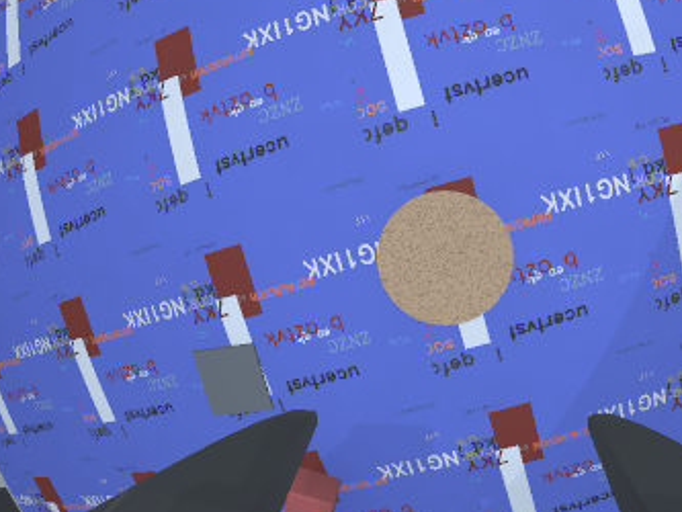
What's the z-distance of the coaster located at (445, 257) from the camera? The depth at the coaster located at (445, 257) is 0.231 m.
It's 0.231 m away.
